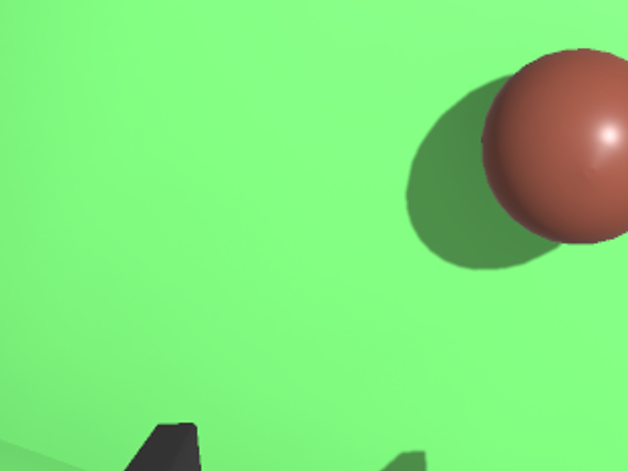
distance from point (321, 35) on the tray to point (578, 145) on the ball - 6.5 cm
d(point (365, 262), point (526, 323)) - 3.9 cm
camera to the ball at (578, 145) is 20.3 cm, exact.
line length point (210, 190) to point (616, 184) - 9.3 cm
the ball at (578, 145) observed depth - 20.3 cm
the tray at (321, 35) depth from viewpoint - 24.1 cm
